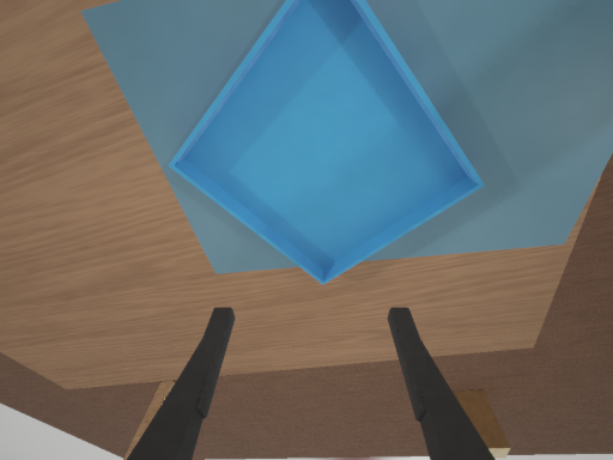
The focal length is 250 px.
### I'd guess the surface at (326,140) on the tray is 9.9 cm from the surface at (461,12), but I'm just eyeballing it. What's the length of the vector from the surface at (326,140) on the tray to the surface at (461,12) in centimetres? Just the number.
13.4

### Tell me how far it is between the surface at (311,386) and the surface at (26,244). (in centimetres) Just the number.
247.7

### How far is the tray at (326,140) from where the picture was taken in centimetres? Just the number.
24.4

